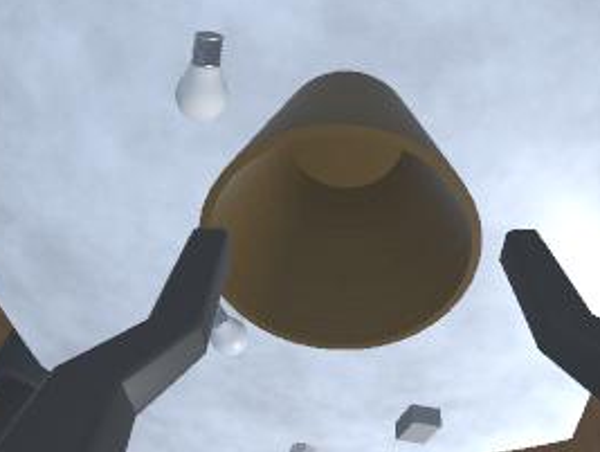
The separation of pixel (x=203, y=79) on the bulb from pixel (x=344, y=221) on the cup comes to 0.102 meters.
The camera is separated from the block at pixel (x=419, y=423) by 0.377 meters.
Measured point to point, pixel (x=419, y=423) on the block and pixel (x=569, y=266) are 0.185 meters apart.
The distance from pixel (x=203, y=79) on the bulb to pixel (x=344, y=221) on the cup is 0.102 meters.
